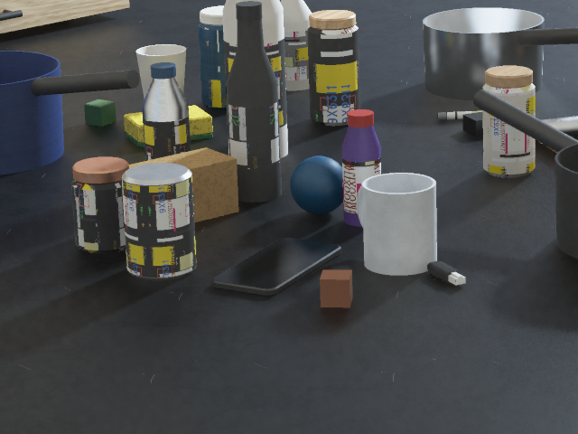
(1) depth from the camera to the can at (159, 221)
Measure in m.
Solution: 2.14
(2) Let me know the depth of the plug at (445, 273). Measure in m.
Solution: 2.13
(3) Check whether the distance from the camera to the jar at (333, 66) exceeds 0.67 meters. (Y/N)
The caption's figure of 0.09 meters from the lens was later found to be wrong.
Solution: Y
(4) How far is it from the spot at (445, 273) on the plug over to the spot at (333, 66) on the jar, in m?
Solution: 0.64
